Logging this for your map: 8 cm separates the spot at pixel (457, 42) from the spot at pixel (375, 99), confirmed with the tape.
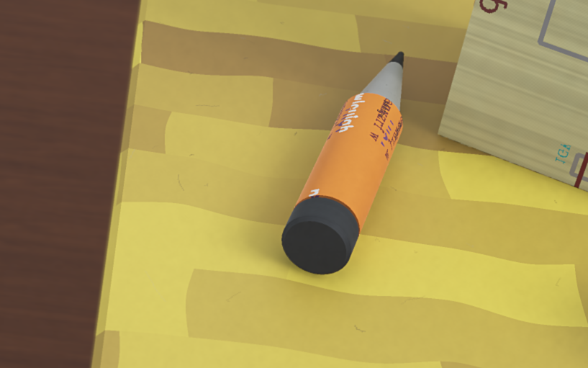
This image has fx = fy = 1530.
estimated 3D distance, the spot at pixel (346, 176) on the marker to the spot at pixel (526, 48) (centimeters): 7
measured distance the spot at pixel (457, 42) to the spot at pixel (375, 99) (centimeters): 8
